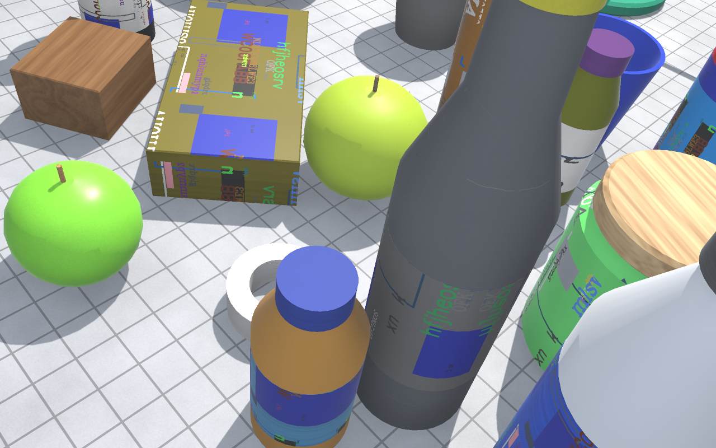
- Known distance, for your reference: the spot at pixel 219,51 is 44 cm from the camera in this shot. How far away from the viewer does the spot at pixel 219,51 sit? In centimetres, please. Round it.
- 44 cm
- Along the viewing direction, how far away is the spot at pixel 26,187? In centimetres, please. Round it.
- 31 cm
